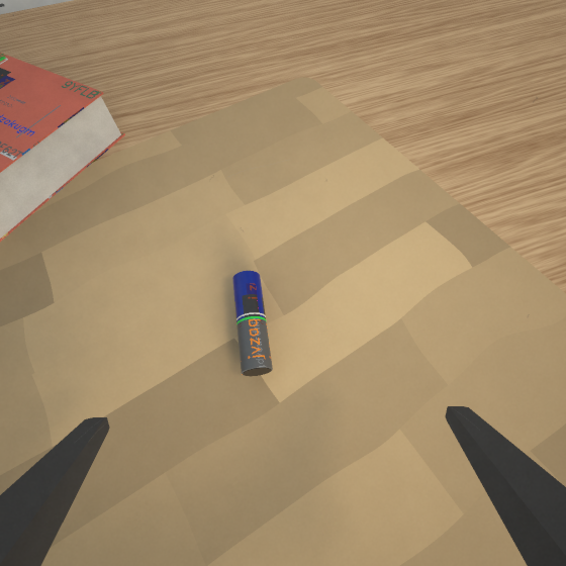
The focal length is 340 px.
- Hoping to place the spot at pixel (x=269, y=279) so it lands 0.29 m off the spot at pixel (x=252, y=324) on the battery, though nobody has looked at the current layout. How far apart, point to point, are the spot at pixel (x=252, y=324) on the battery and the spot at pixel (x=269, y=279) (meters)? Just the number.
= 0.04
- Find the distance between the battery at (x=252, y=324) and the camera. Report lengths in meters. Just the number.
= 0.16
